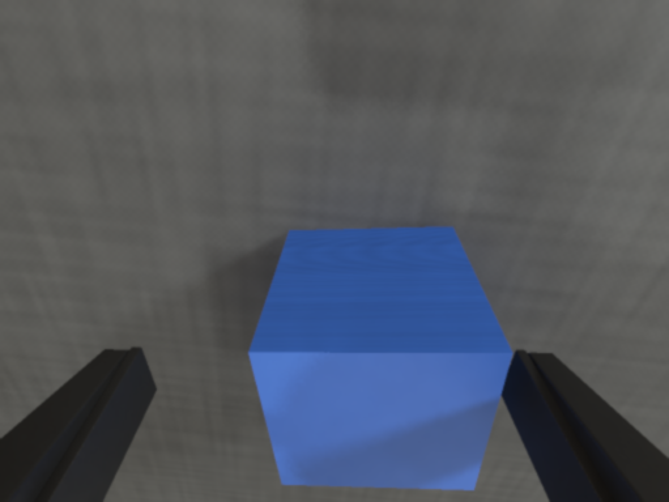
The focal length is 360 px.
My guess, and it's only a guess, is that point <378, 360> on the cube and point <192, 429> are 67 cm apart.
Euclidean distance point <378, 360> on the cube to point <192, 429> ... 14 cm.
